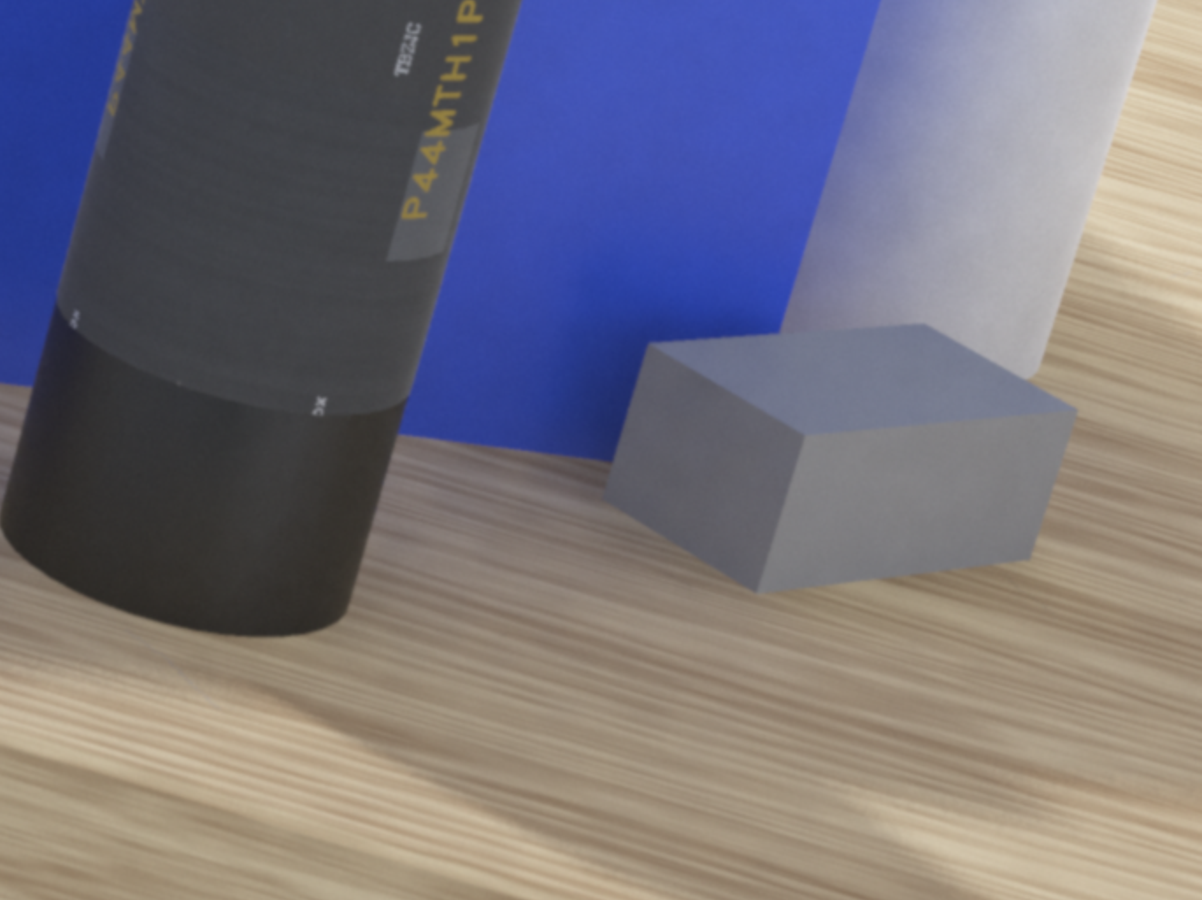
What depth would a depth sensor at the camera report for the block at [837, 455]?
Roughly 40.8 in from the viewpoint.

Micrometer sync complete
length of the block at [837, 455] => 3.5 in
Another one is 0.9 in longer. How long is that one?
It works out to 4.4 in.

